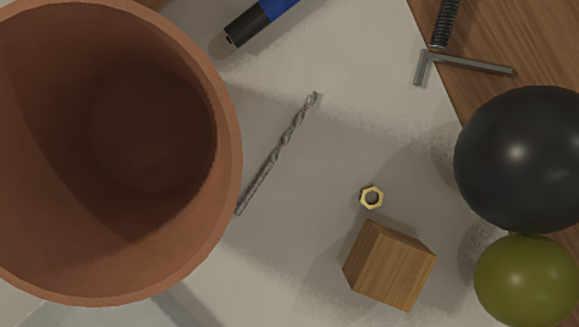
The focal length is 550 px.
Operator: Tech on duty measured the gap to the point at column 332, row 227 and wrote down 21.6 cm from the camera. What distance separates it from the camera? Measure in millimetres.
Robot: 216 millimetres
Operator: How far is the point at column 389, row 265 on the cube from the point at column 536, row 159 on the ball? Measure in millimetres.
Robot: roughly 59 millimetres
